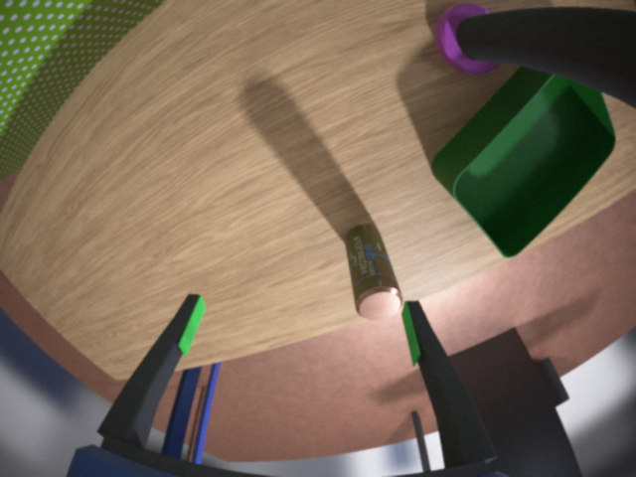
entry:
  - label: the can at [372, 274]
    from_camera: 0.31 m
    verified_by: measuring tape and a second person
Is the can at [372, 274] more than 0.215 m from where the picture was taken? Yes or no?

Yes

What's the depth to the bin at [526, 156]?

0.338 m

